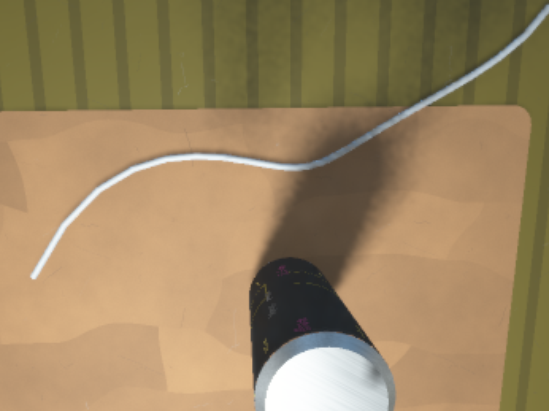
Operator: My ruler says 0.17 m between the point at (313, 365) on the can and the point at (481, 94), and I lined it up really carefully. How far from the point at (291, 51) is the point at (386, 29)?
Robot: 0.046 m.
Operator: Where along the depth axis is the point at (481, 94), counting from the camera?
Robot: 0.227 m.
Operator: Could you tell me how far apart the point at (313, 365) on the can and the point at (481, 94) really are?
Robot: 0.17 m.
